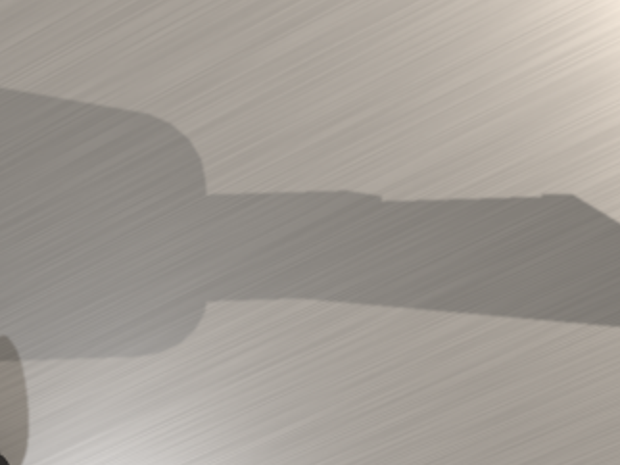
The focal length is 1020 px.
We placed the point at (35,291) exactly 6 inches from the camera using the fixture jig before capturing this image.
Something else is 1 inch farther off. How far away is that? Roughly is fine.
Going by the figure you gave, it's 7 inches.
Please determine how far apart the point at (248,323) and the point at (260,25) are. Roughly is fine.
Straight line: 2 inches.
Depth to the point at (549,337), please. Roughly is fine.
6 inches.
